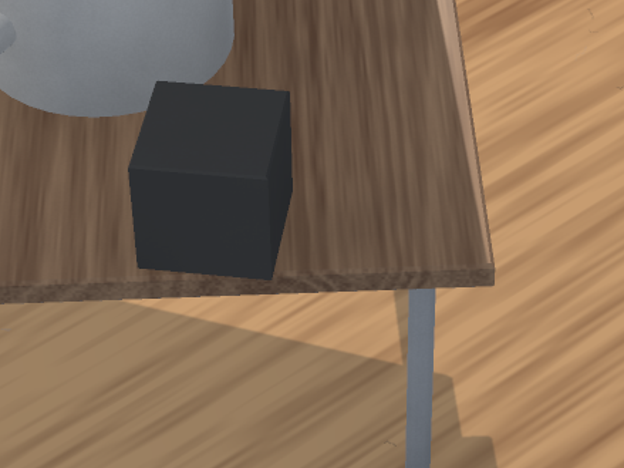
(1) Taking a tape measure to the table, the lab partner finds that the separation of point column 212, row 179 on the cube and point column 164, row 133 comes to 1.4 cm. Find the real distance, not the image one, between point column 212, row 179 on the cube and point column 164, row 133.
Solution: 1.4 cm
